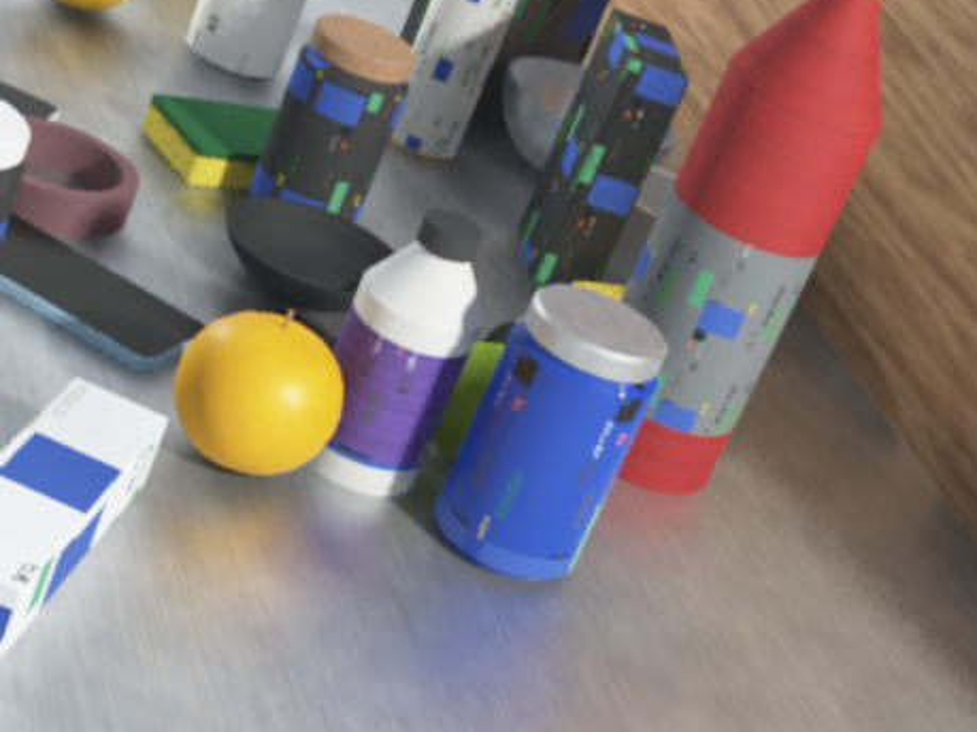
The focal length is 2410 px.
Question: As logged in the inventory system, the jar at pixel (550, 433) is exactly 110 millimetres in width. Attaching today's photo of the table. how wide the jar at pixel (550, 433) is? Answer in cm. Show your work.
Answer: Actual span ≈ 11.0 cm (as stated)
Answer: 11.0 cm
